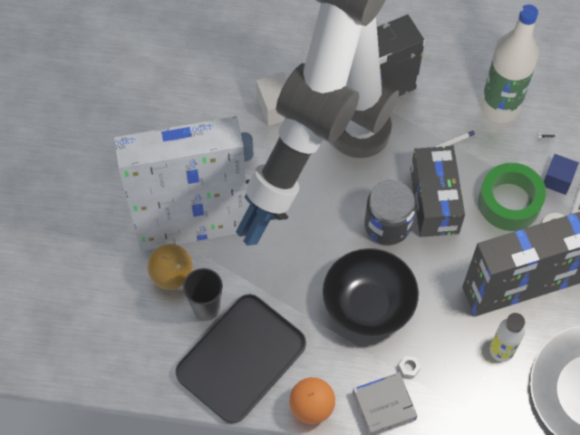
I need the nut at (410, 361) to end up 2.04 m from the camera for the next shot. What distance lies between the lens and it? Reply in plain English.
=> Looks like 2.05 m.
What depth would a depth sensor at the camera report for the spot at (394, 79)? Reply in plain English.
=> About 2.22 m.
